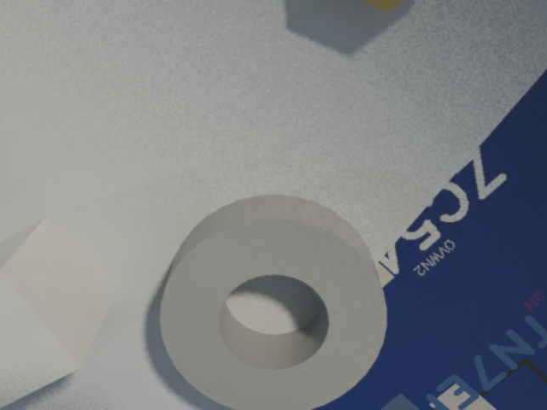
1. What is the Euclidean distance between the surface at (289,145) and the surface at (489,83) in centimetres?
5.9 centimeters
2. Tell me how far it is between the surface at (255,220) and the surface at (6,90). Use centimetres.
7.9 centimeters
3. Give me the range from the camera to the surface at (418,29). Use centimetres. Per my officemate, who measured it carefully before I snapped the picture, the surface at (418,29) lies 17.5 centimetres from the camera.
17.5 centimeters
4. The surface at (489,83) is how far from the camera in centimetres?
18 centimeters
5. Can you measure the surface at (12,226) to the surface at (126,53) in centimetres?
6.4 centimeters
